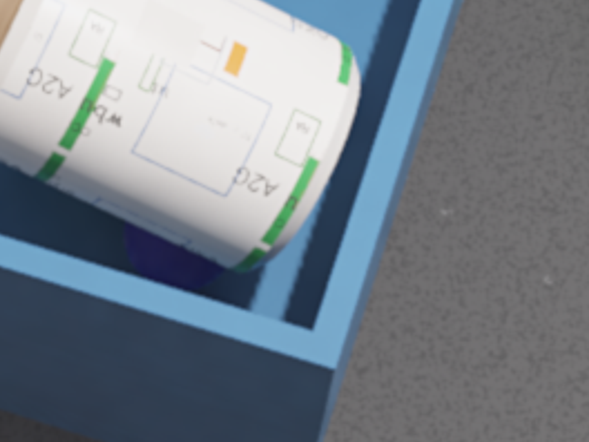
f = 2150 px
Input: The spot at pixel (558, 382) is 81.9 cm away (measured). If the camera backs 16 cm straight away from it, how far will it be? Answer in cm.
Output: That comes to 97.9 cm.
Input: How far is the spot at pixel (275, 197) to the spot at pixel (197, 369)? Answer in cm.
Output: It comes to 6.3 cm.
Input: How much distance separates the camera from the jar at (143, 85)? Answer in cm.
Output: It's 69.4 cm away.
